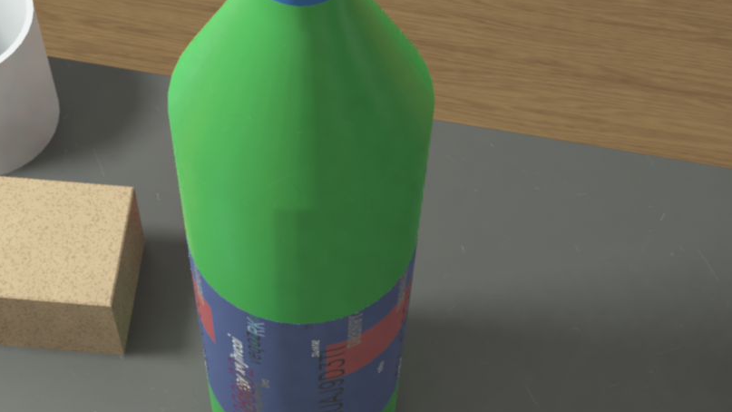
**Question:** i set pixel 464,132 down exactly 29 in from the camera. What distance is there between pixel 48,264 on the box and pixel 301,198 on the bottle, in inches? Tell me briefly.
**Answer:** Straight line: 9.2 in.

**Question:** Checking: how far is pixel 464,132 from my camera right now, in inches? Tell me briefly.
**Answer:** It's 29 in, as stated.

